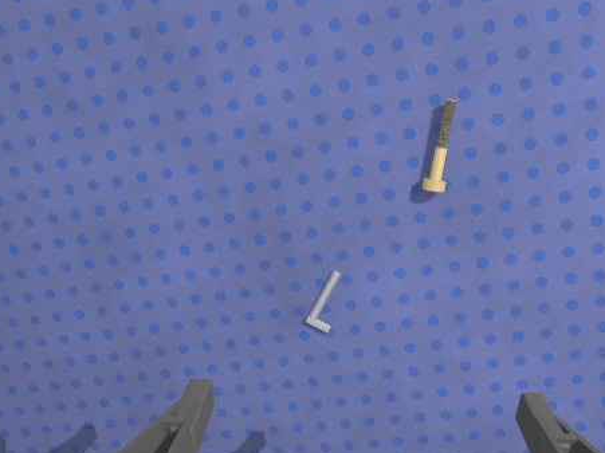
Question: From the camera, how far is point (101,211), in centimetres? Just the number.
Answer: 26.9

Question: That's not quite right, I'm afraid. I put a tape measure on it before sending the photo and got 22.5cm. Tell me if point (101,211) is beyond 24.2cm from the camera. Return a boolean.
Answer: false

